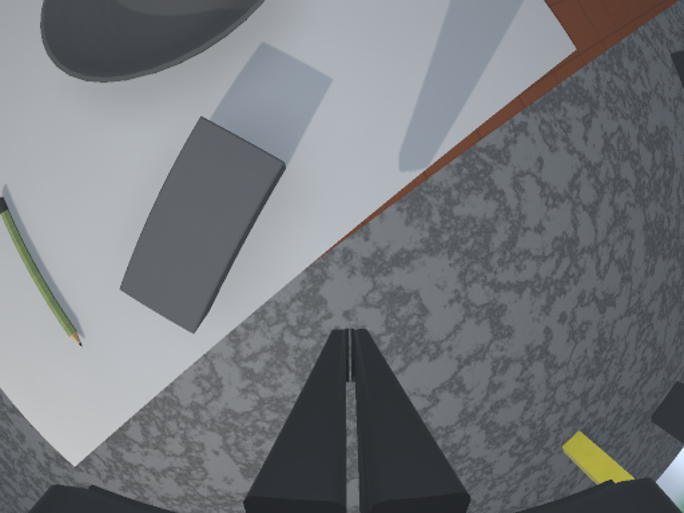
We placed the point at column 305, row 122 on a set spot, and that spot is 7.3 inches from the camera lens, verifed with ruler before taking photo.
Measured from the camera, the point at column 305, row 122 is 7.3 inches away.
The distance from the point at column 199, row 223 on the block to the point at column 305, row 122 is 3.4 inches.
